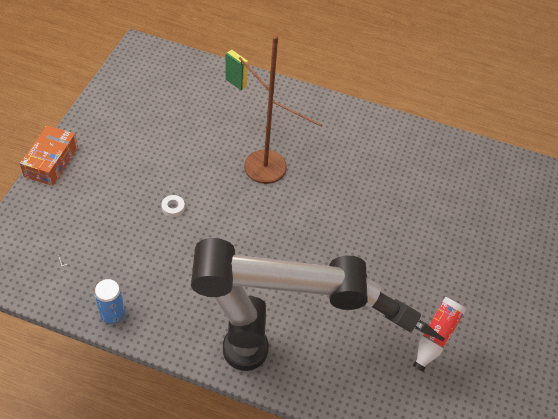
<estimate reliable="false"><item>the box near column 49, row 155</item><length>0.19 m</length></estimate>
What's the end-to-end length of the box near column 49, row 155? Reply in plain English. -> Approximately 0.17 m.
